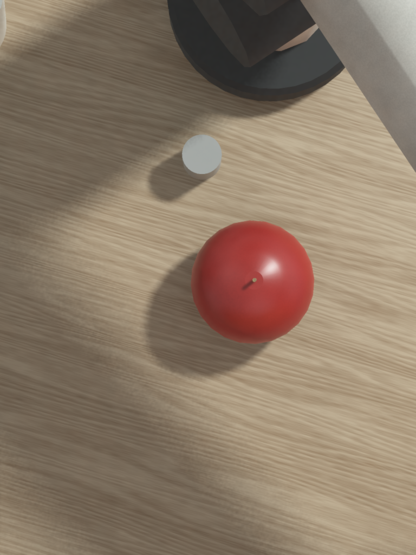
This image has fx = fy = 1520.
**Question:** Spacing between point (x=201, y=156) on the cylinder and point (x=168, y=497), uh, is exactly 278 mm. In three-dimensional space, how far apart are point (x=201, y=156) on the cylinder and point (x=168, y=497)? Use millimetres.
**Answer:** 278 mm

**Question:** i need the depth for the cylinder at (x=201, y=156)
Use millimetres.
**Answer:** approximately 1205 mm

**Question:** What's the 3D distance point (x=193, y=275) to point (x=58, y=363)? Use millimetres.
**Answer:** approximately 142 mm

